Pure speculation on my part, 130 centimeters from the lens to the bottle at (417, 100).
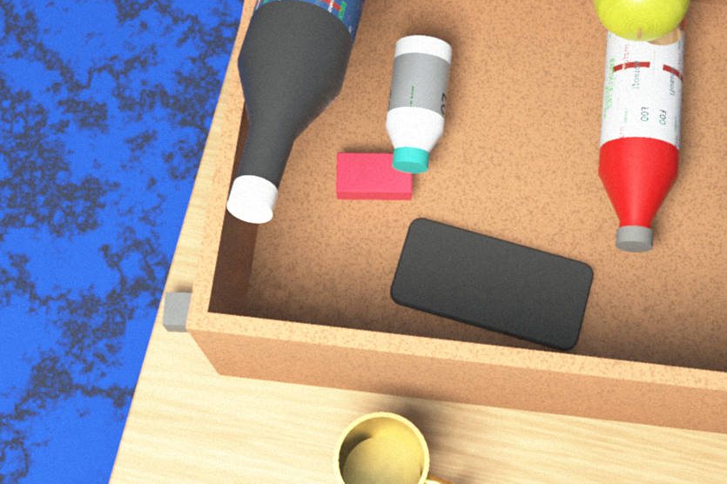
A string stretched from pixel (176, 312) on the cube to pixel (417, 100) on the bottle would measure 25.9 centimeters.
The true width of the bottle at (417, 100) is 4.7 centimeters.
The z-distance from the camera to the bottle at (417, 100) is 96 centimeters.
